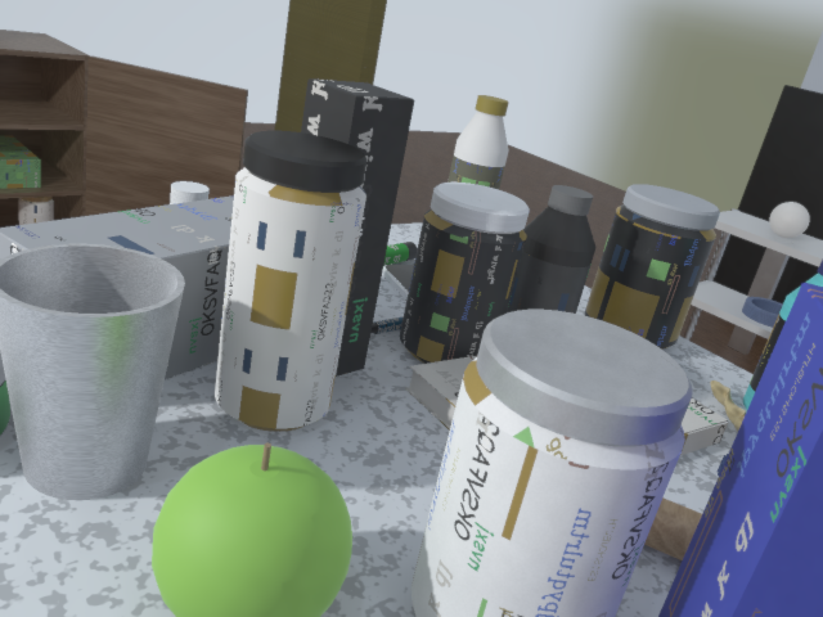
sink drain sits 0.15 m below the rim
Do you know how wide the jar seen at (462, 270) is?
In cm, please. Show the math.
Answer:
Distance from the camera ≈ 49.0 cm
Edge pixels: (414, 266), (511, 286)
Apparent span = √((511 − 414)² + (286 − 266)²) = 99 px
Focal length ≈ 750 px
Physical span = distance from the camera × apparent span / focal length = 49.0 × 99 / 750 = 6.5 cm
